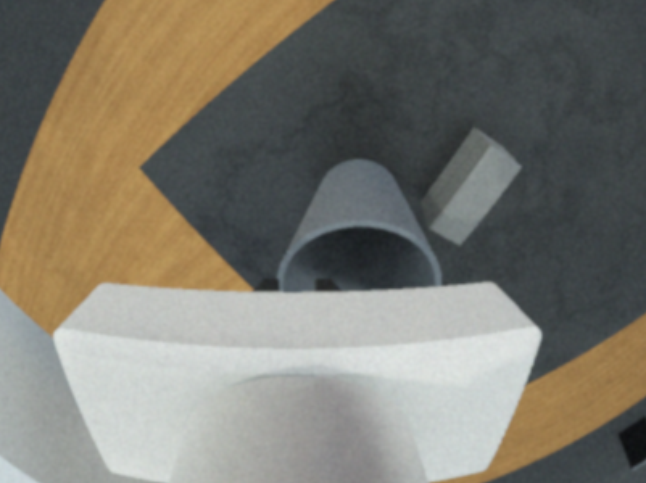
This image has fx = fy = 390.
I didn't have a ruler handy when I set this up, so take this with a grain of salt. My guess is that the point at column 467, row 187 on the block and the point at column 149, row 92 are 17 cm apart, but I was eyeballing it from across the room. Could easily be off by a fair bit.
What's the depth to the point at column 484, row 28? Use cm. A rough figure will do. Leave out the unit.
20
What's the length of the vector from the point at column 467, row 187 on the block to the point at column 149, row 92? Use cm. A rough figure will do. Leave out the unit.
22
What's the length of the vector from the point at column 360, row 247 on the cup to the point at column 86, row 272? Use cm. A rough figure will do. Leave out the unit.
28
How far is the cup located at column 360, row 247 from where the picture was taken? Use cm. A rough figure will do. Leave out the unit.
26
